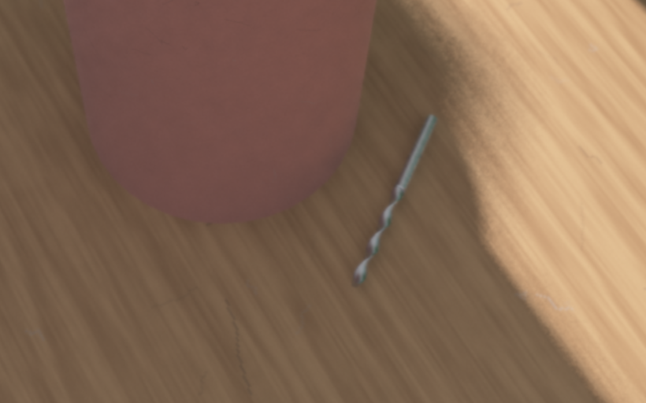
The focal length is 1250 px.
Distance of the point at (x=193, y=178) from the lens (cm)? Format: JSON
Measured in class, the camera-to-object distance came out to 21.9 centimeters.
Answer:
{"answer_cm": 21.9}
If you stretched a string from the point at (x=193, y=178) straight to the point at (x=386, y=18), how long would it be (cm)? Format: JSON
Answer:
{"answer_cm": 6.3}
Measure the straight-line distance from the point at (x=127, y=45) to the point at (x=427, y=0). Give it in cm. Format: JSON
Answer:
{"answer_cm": 9.1}
